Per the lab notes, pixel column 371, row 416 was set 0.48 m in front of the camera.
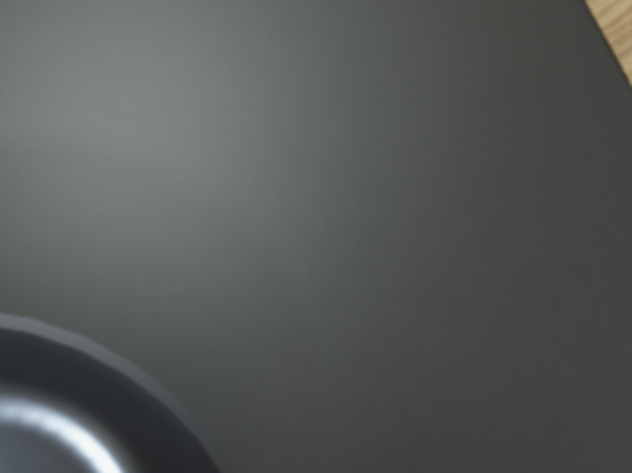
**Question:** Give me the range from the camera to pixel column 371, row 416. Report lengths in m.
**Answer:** 0.48 m.

